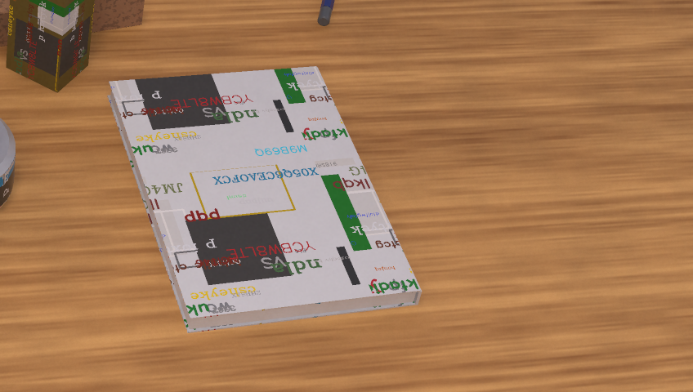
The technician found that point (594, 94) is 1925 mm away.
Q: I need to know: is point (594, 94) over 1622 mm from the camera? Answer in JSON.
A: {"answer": true}
